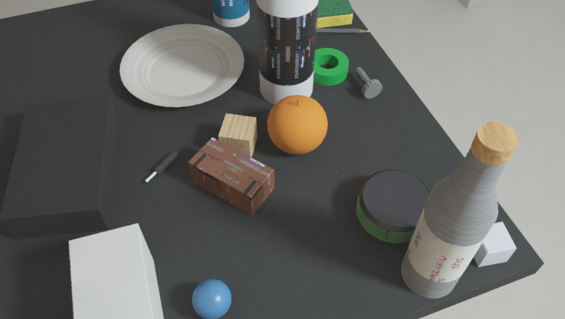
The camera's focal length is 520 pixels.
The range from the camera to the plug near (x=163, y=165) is 0.647 metres.
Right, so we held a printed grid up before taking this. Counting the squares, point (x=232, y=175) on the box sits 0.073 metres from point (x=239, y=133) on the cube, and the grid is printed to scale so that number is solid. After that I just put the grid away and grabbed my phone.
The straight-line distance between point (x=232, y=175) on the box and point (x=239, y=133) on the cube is 0.073 metres.
